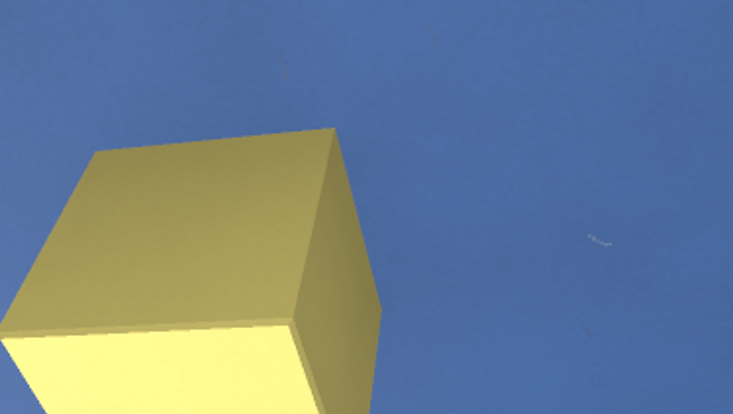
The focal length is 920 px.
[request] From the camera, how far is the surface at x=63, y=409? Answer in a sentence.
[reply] The z-distance from the camera to the surface at x=63, y=409 is 10.1 centimeters.
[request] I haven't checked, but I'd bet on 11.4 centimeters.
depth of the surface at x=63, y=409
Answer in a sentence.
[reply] The z-distance from the camera to the surface at x=63, y=409 is 10.1 centimeters.
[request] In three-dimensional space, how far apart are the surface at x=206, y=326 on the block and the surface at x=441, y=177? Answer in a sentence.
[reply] Measured point to point, the surface at x=206, y=326 on the block and the surface at x=441, y=177 are 3.9 centimeters apart.
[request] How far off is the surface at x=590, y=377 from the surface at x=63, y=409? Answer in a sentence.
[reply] The straight-line distance between the surface at x=63, y=409 and the surface at x=590, y=377 is 7.5 centimeters.
